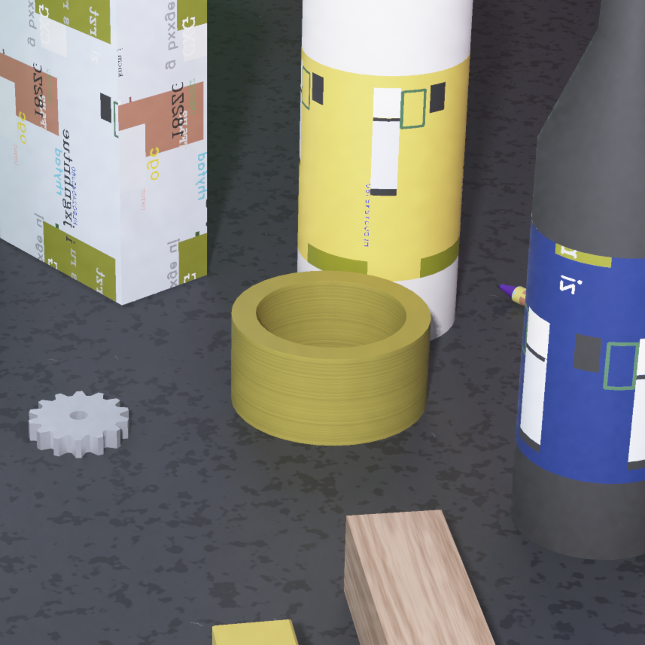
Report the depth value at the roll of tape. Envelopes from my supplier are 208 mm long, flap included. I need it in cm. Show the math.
Actual size ≈ 9.8 cm
Edge pixels: (231, 357), (428, 357)
Apparent size = 428 − 231 = 197 px
Focal length ≈ 2150 px
Depth = focal length × actual size / apparent size = 2150 × 9.8 / 197 = 107.0 cm
